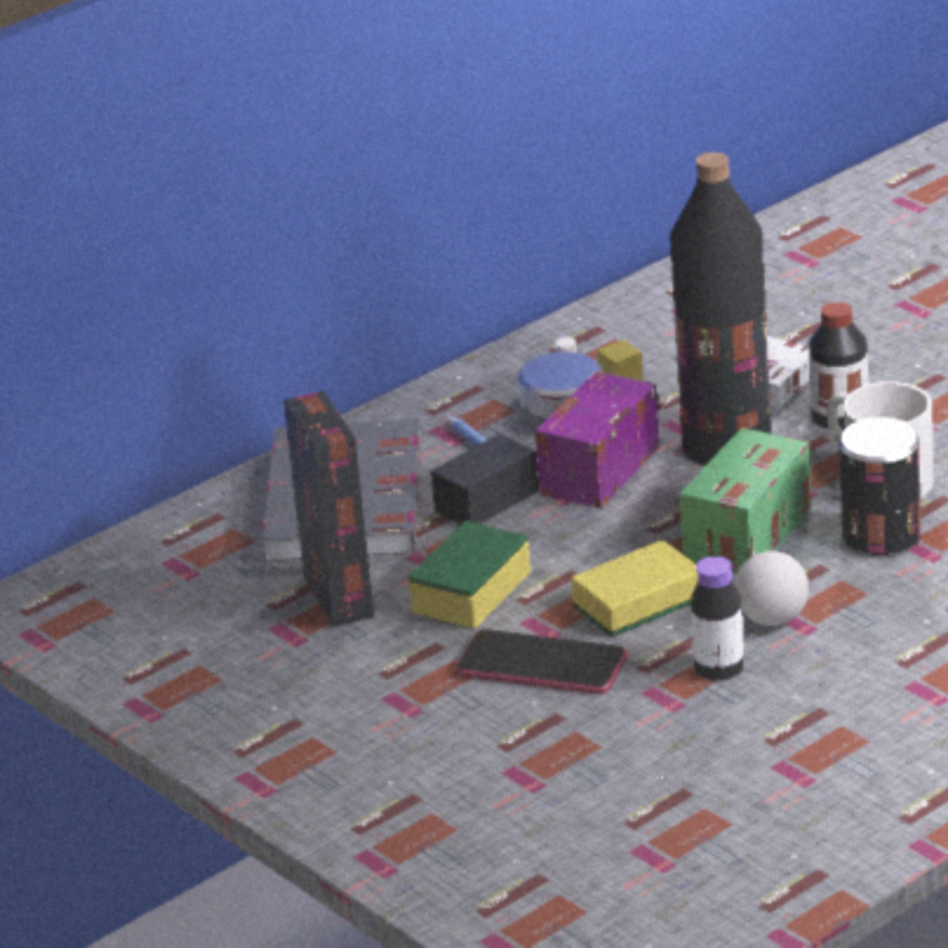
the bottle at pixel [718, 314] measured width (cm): 9
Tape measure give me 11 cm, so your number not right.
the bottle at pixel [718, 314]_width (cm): 11
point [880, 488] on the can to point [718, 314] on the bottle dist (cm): 31
